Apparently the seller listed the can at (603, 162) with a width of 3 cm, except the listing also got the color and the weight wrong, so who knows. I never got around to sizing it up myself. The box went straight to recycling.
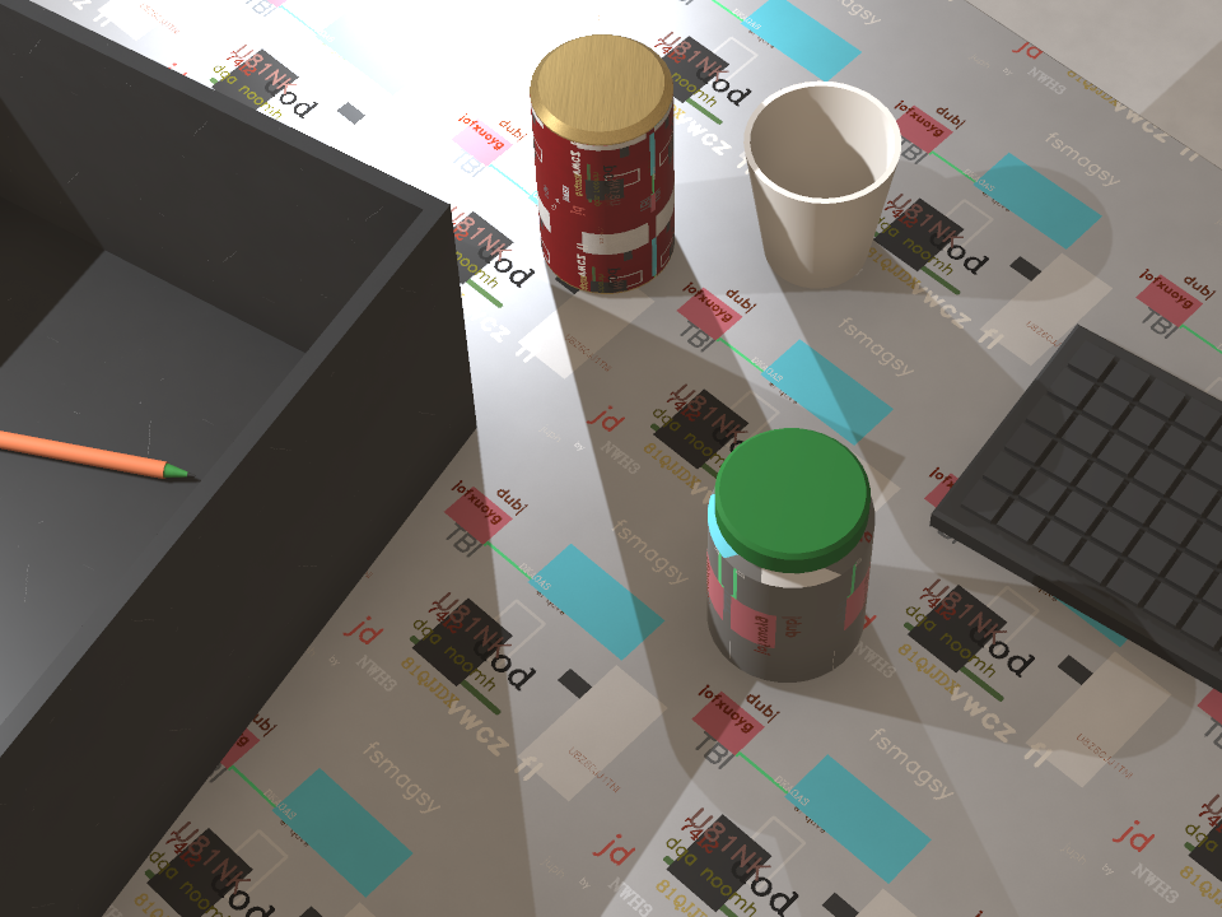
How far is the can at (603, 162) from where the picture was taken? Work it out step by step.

Real size ≈ 6.5 cm
Opposite edges: (535, 165), (674, 162)
Apparent size = √((674 - 535)² + (165 - 162)²) = 139 px
Focal length ≈ 2750 px
Depth = focal length × real size / apparent size = 2750 × 6.5 / 139 = 128.6 cm
